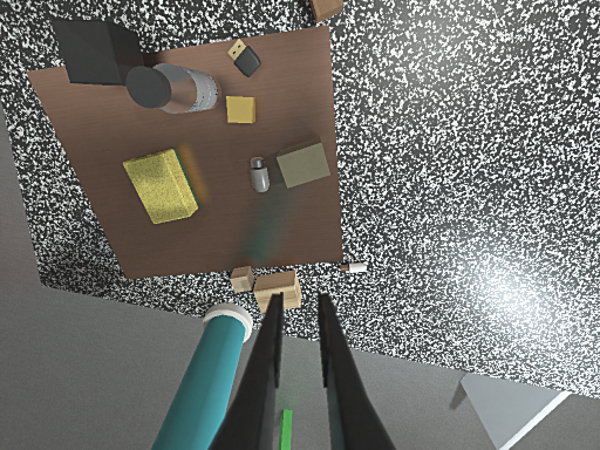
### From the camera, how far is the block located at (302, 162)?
31.9 cm

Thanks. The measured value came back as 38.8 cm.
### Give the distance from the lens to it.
38.8 cm

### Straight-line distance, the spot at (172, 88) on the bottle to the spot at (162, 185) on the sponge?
19.1 cm

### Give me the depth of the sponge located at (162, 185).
42.7 cm

